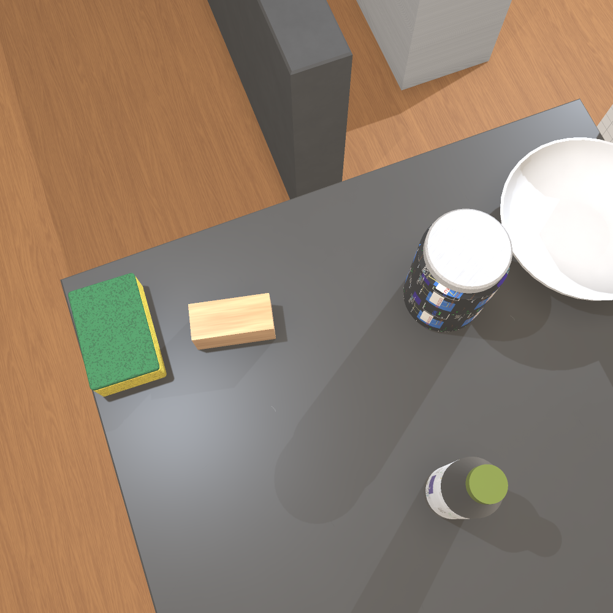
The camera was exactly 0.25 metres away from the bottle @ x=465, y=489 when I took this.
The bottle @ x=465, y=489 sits 0.25 metres from the camera.
